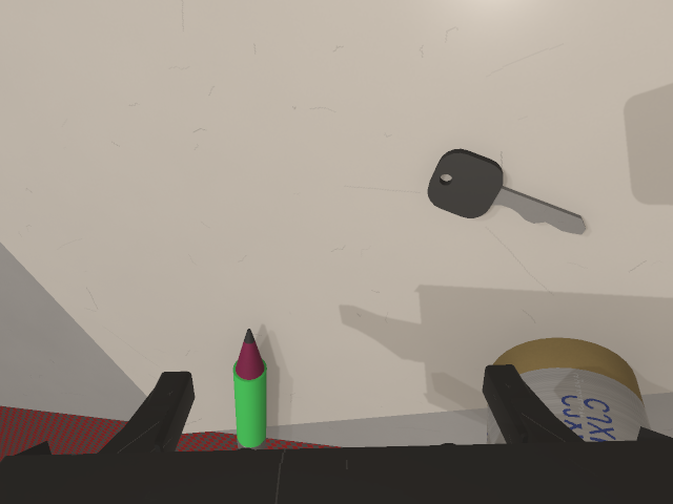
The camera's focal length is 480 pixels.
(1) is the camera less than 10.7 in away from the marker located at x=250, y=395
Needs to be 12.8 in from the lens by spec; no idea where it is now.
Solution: yes
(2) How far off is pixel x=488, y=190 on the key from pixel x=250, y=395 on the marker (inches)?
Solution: Around 5.8 in, point to point.
